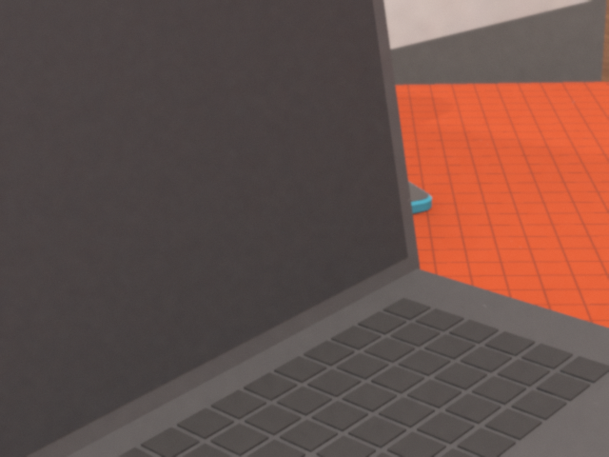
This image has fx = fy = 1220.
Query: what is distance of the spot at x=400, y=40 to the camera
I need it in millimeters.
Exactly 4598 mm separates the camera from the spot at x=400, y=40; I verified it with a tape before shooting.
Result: 4598 mm
